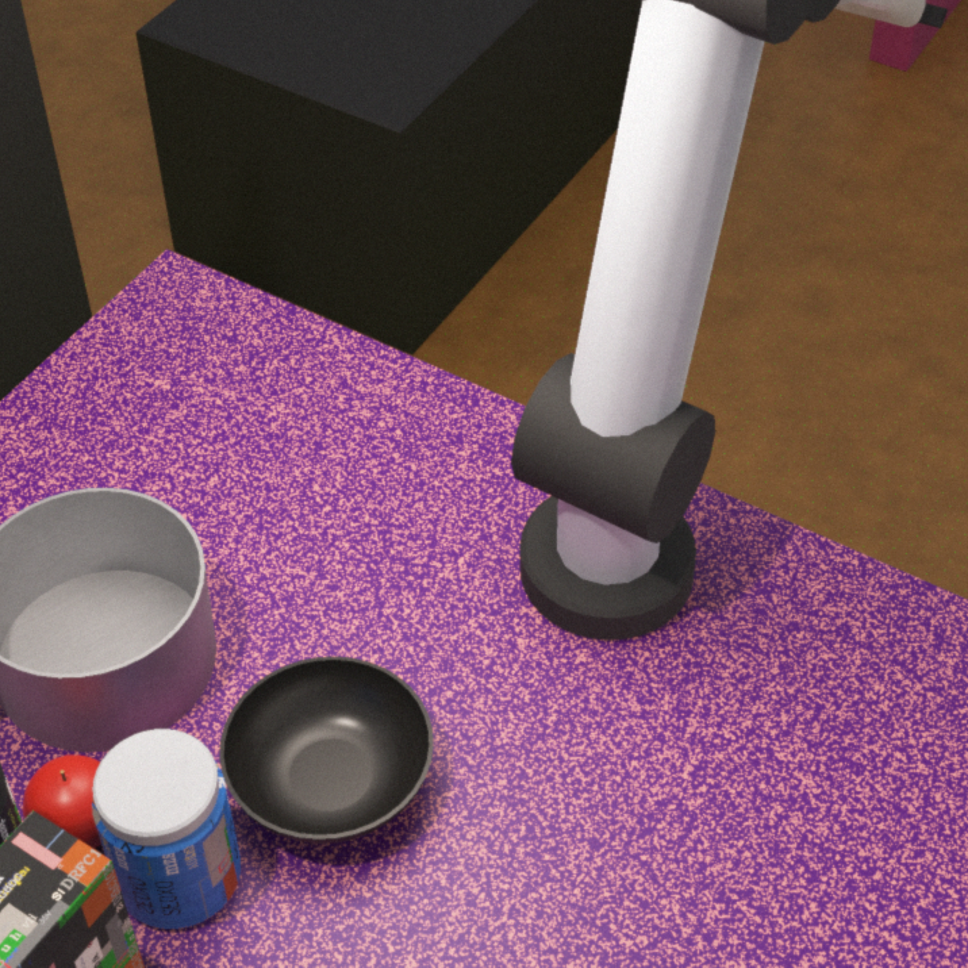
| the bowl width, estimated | 0.14 m |
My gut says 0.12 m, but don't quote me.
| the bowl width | 0.14 m |
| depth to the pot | 1.398 m |
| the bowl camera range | 1.312 m |
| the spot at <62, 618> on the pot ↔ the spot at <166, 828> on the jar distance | 0.3 m |
